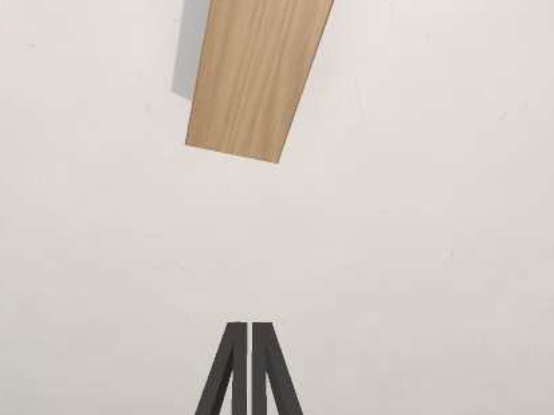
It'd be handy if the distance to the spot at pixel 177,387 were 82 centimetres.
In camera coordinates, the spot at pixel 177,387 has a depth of 58.9 centimetres.
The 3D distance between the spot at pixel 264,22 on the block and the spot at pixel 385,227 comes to 22.1 centimetres.
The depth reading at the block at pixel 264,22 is 24.4 centimetres.
